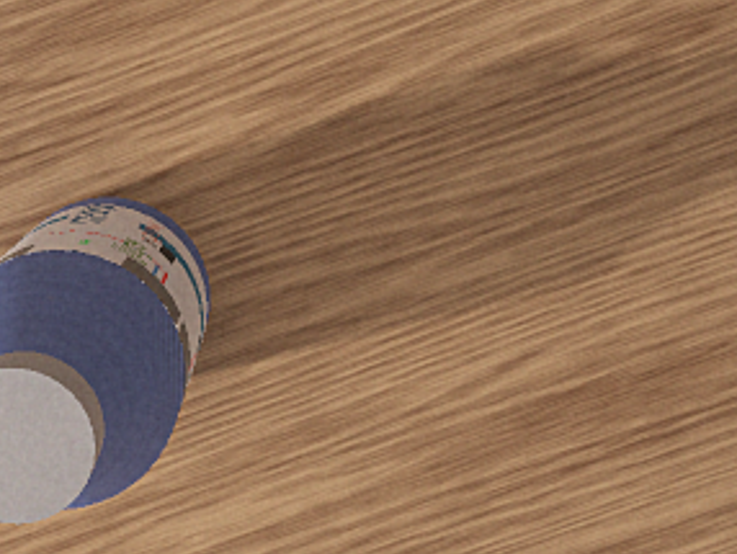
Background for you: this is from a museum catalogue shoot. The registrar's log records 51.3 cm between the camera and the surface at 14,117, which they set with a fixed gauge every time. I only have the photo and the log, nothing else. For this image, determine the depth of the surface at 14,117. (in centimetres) 51.3 cm
